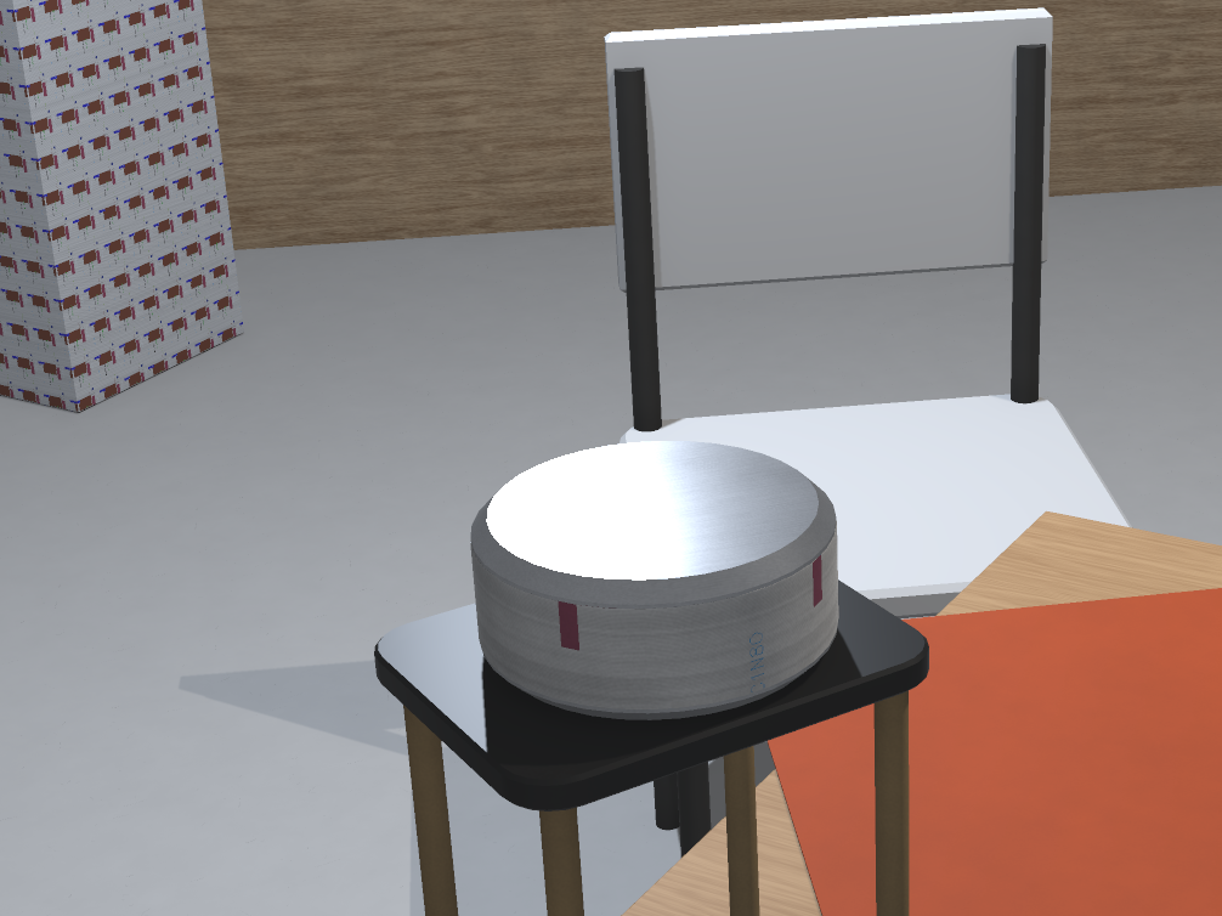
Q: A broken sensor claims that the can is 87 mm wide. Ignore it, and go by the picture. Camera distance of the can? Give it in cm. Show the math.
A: Real size: about 8.3 cm
Endpoints: (474, 586), (837, 574)
Size in the image = sqrt((837 - 474)^2 + (586 - 574)^2) = 363 px
Focal length: about 2410 px
Depth = focal length * real size / size in the image = 2410 * 8.3 / 363 = 55.1 cm
